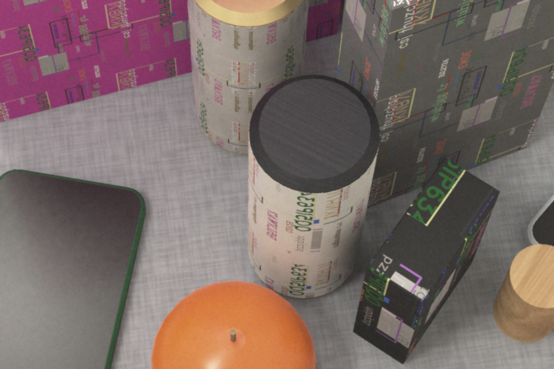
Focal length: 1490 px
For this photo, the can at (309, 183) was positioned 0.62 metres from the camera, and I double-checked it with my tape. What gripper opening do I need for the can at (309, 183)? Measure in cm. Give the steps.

Depth = 62.0 cm (given)
Edge pixels: (248, 185), (370, 187)
Apparent size = √((370 - 248)² + (187 - 185)²) = 122 px
Real size = depth × apparent size / focal length = 62.0 × 122 / 1490 = 5.1 cm
